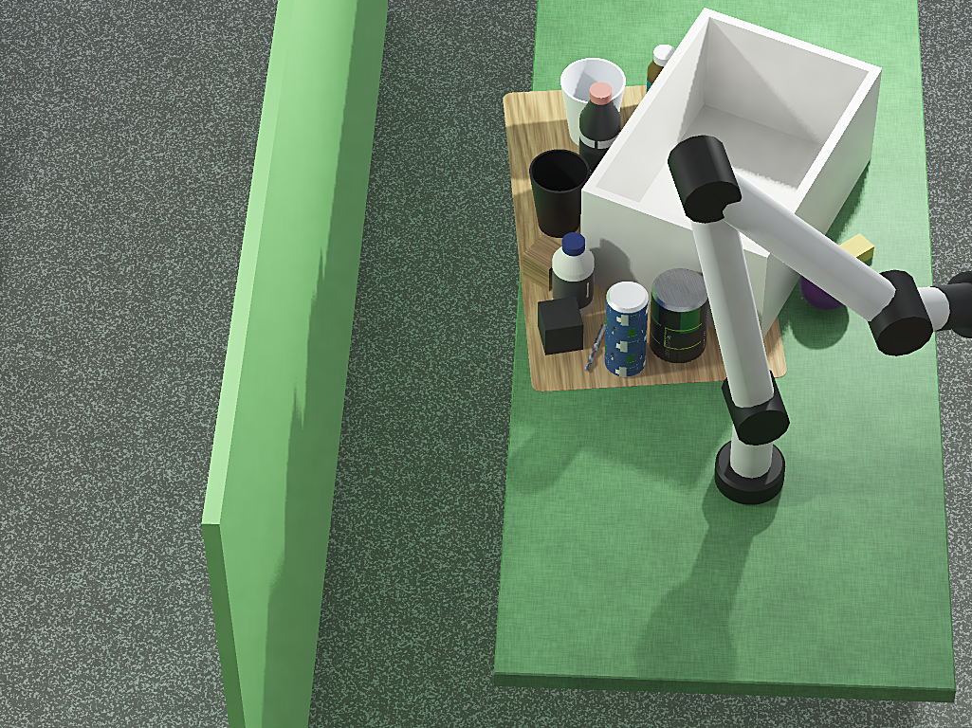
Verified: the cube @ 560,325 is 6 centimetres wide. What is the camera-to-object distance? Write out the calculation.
Physical size = 6.0 cm (from the question)
Opposite edges: (539, 328), (582, 322)
Apparent size = √((582 − 539)² + (328 − 322)²) = 43 px
Focal length ≈ 3040 px
Distance = focal length × physical size / apparent size = 3040 × 6.0 / 43 = 424.2 cm
